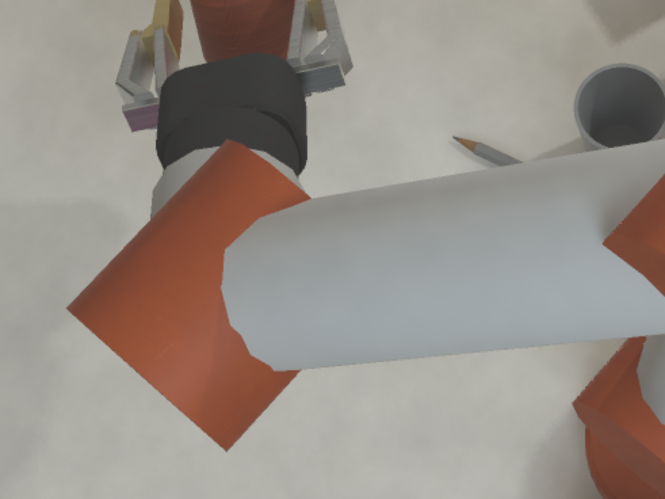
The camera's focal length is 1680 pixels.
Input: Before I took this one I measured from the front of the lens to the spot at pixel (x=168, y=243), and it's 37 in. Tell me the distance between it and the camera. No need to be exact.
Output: 37 in
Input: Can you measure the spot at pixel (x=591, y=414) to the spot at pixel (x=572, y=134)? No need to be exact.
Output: 14 in
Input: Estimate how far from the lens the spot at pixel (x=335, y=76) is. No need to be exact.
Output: 44 in
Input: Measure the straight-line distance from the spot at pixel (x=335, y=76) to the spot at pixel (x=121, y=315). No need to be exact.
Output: 10 in
